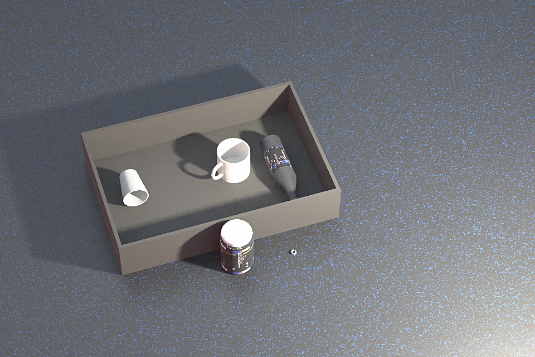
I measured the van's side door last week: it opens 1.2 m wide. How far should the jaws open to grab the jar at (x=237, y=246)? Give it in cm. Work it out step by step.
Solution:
Distance from the camera ≈ 366.3 cm
Opposite edges: (220, 246), (253, 246)
Span in the image = 253 − 220 = 33 px
Focal length ≈ 1440 px
True span = distance from the camera × span in the image ÷ focal length = 366.3 × 33 ÷ 1440 = 8.4 cm
